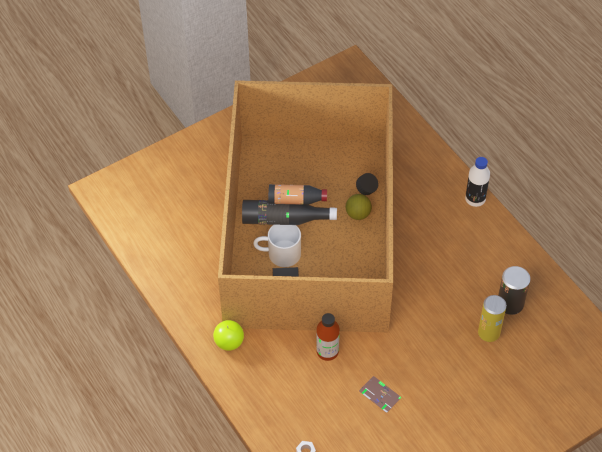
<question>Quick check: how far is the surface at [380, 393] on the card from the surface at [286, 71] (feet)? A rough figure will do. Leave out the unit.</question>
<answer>6</answer>
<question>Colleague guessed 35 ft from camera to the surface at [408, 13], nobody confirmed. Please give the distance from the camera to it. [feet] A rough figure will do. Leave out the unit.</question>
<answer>16</answer>
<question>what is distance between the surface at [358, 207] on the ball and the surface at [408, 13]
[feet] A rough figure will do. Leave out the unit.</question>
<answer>6</answer>
